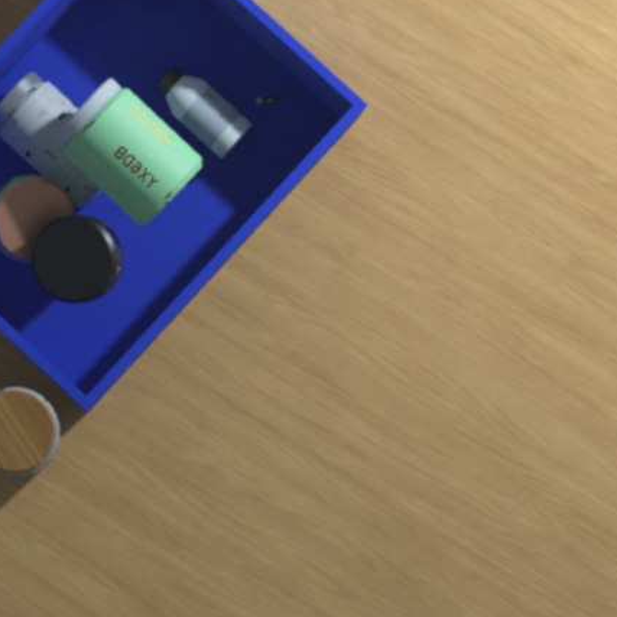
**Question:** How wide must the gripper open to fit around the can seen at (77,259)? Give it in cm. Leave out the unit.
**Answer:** 9

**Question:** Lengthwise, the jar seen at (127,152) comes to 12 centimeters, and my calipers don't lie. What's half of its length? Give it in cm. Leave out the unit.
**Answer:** 6

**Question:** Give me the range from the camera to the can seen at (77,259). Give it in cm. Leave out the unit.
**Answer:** 270

